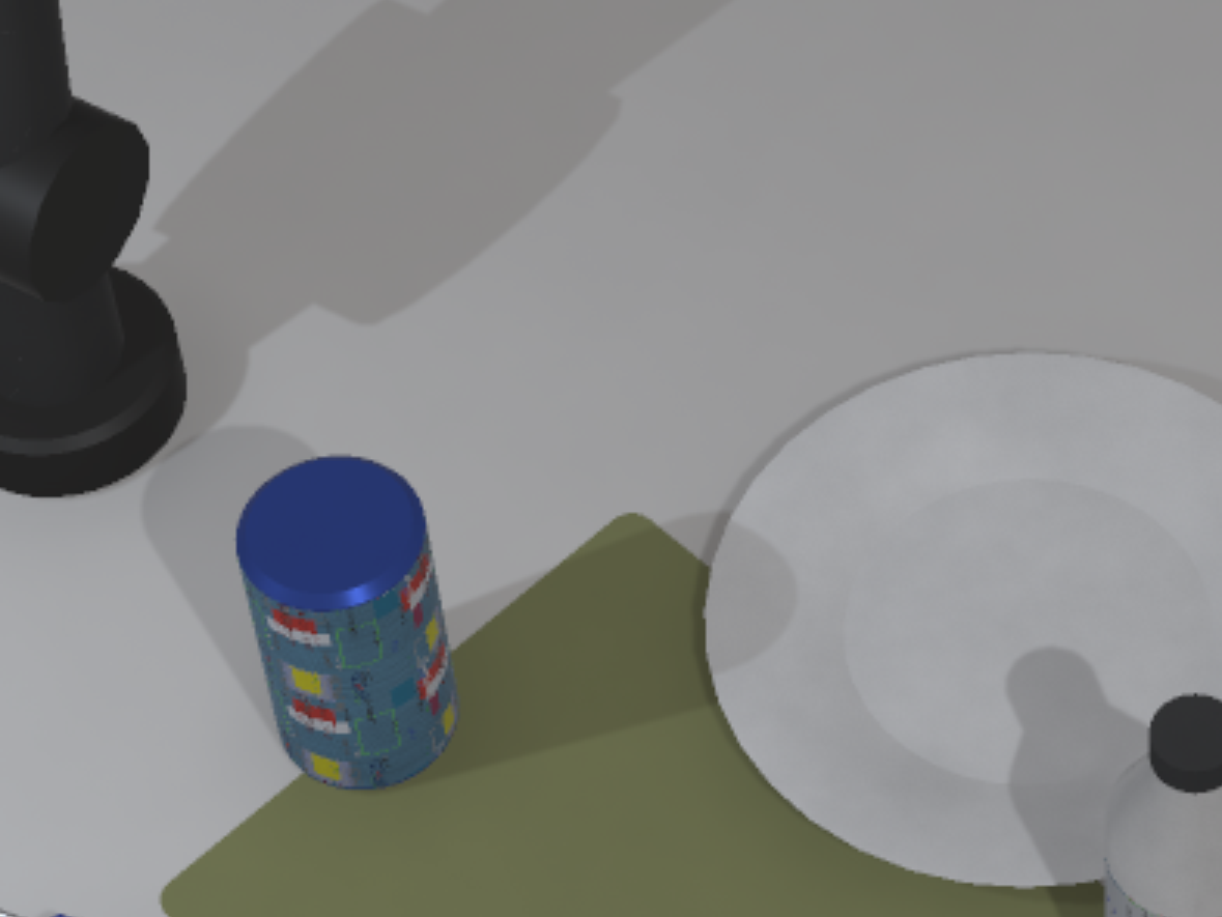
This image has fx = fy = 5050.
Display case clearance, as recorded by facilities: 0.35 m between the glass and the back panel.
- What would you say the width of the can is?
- approx. 0.06 m
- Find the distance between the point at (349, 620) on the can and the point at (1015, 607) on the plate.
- approx. 0.26 m
